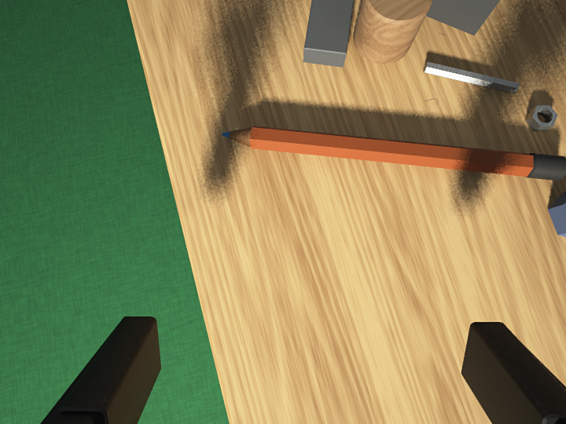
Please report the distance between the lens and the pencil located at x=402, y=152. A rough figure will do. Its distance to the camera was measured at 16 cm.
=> 16 cm
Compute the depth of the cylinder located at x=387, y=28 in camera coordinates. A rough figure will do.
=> 15 cm
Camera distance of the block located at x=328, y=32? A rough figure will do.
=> 17 cm
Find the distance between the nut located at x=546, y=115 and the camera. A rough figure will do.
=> 17 cm
